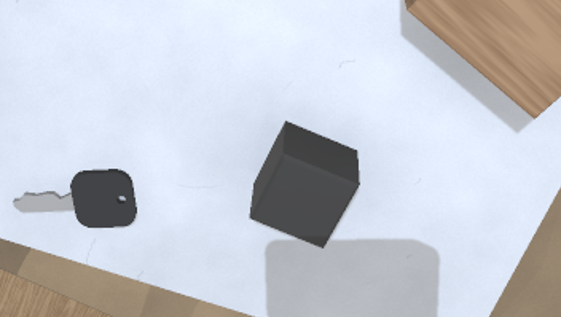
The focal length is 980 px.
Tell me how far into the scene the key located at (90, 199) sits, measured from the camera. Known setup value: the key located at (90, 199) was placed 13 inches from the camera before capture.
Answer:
13 inches.
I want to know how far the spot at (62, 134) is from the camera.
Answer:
12.7 inches.
